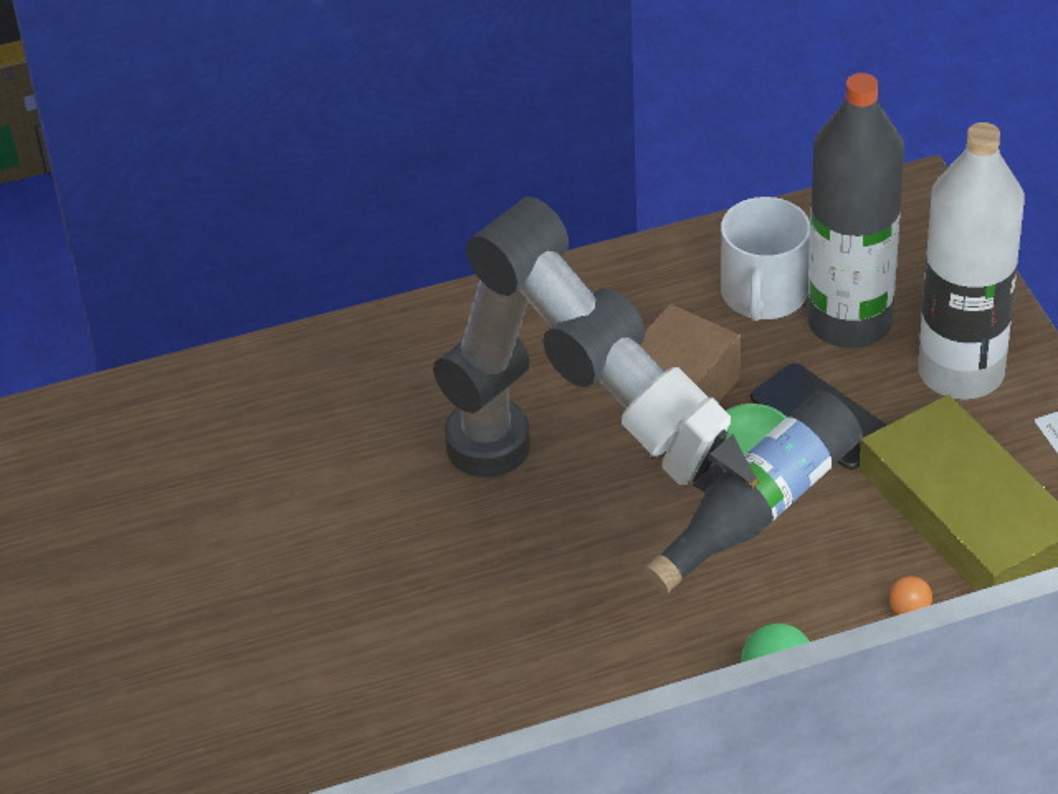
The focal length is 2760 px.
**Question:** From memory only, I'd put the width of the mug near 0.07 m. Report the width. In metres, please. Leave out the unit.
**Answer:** 0.09

